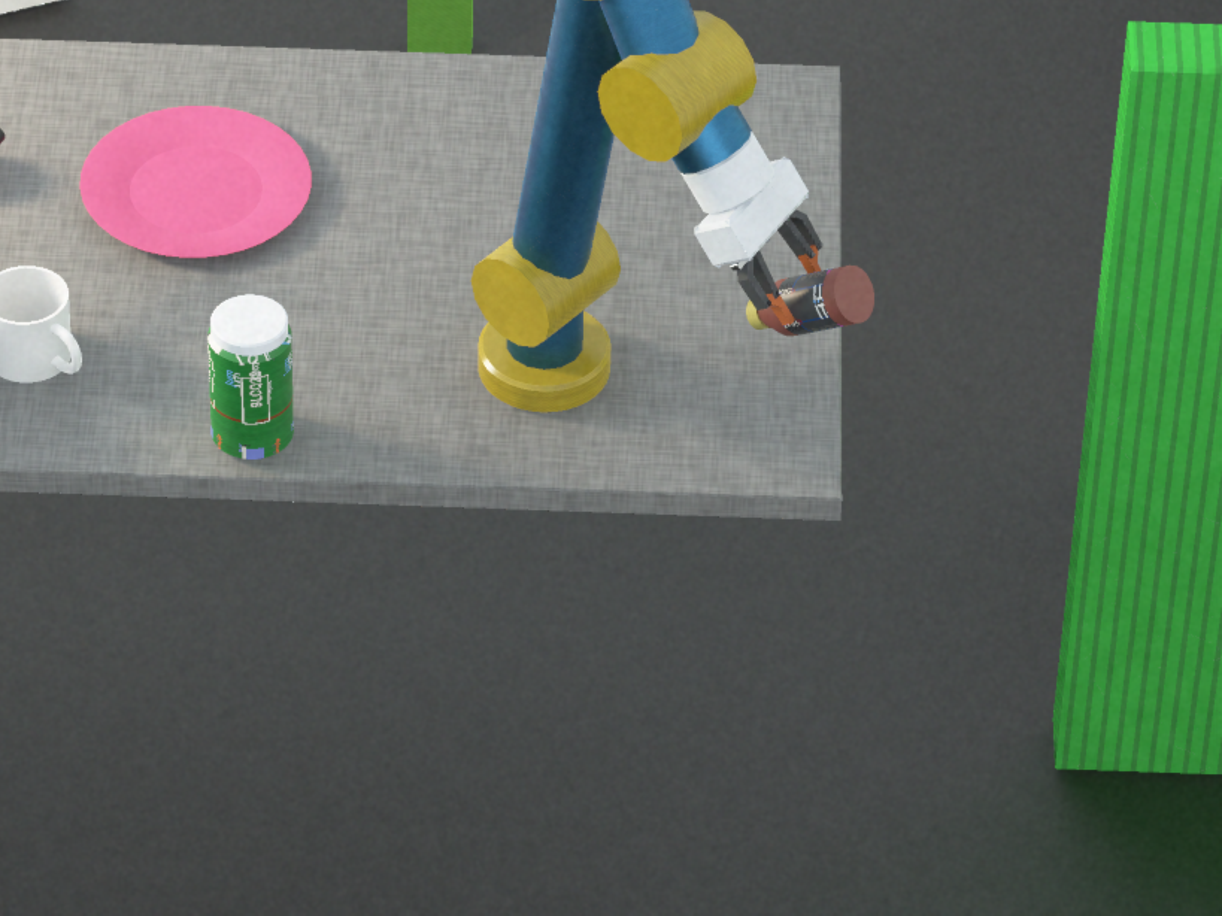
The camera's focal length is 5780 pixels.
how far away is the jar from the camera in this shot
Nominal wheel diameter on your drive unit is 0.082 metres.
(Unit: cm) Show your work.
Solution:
Physical size ≈ 16.0 cm
Opposite edges: (249, 295), (252, 458)
Size in the image = √((252 − 249)² + (458 − 295)²) = 163 px
Depth = focal length × physical size / size in the image = 5780 × 16.0 / 163 = 567.4 cm
